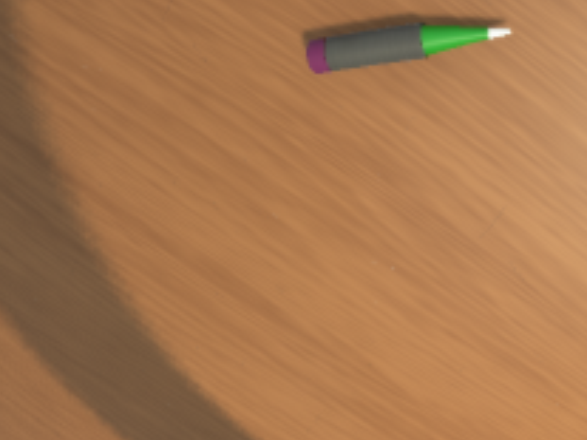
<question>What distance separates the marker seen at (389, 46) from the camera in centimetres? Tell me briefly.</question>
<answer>I'd say 30.1 cm.</answer>
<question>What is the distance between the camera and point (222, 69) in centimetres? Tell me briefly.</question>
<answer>36 cm.</answer>
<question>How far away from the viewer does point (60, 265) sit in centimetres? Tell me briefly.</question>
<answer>Estimated at 48.7 cm.</answer>
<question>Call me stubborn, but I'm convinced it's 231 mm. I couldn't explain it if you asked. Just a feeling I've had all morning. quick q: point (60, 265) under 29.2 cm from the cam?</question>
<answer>no</answer>
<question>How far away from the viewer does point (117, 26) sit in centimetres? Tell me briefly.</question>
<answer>Estimated at 37.1 cm.</answer>
